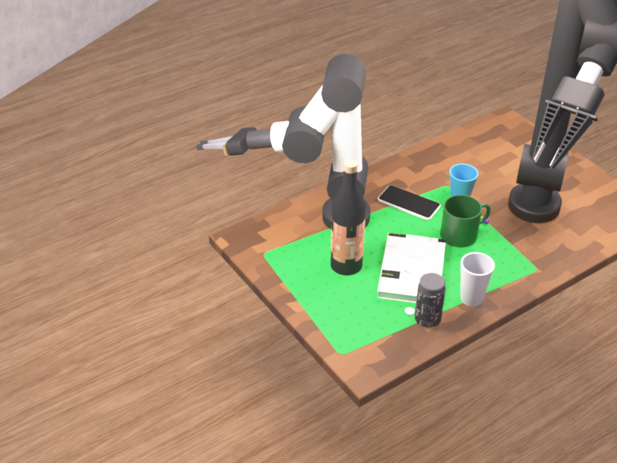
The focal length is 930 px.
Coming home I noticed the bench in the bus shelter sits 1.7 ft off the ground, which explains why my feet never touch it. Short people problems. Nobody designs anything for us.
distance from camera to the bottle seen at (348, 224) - 6.8 ft
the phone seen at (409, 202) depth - 7.7 ft
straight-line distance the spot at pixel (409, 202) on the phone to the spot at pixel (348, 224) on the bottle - 1.1 ft
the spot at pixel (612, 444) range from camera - 8.7 ft
